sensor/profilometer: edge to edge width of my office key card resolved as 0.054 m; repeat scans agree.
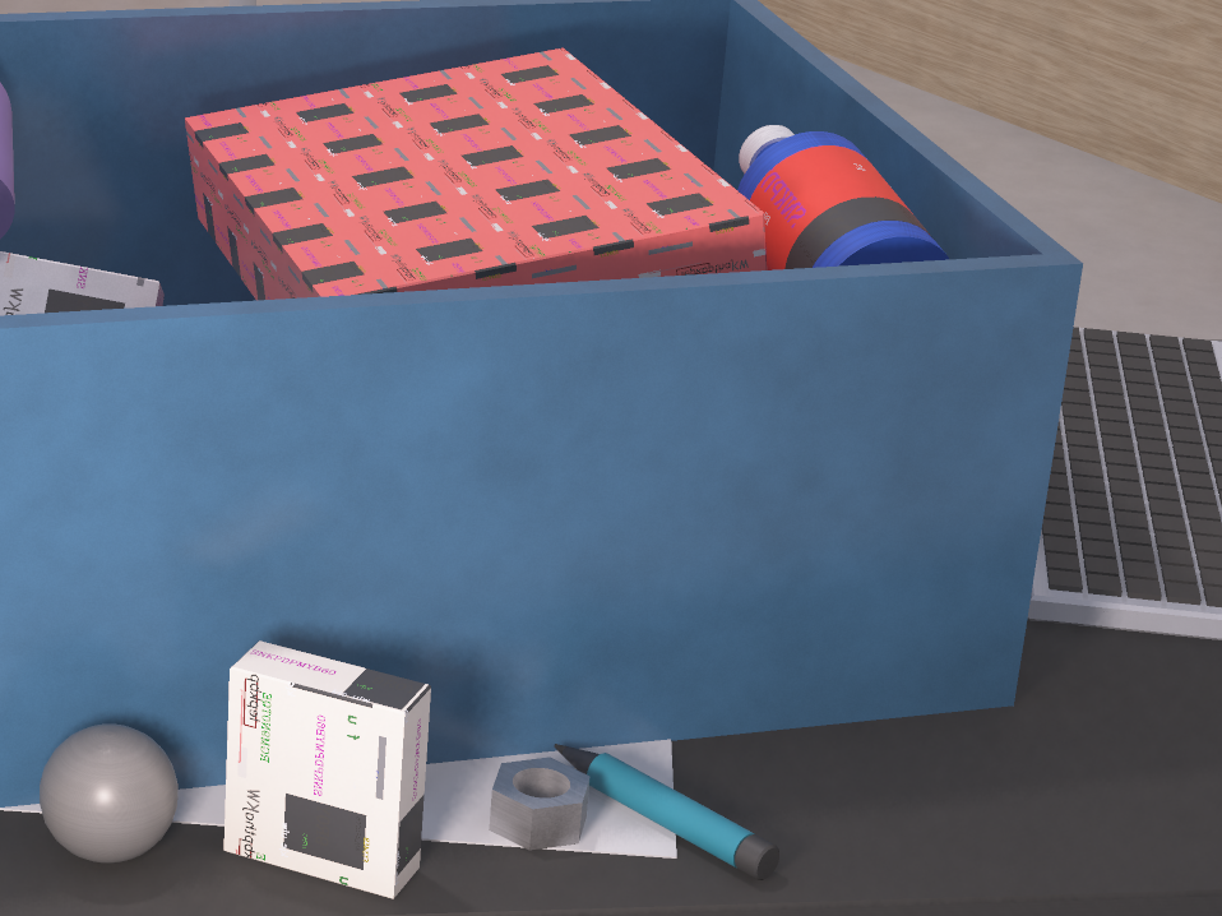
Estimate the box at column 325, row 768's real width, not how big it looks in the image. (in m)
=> 0.08
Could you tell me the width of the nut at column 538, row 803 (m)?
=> 0.04
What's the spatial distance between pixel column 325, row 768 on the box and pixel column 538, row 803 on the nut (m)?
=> 0.1
